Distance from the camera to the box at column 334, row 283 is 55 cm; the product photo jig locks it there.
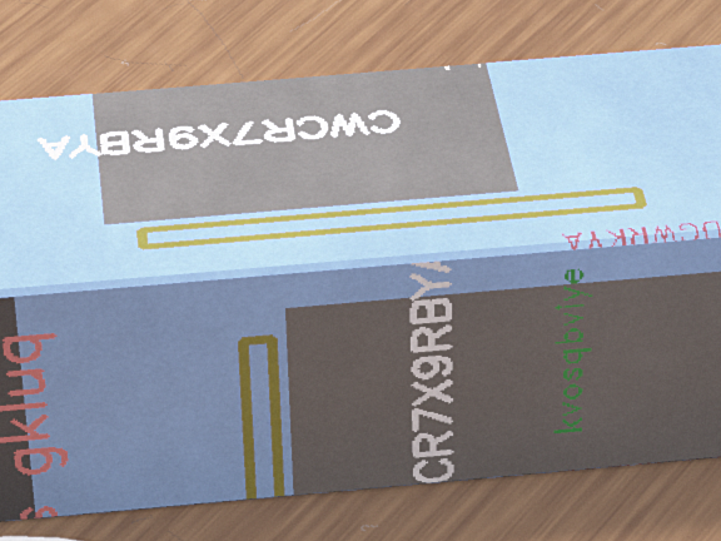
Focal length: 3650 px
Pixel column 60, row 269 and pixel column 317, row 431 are 5 cm apart.
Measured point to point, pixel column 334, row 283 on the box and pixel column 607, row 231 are 4 cm apart.
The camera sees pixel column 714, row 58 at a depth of 59 cm.
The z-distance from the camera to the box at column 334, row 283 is 55 cm.
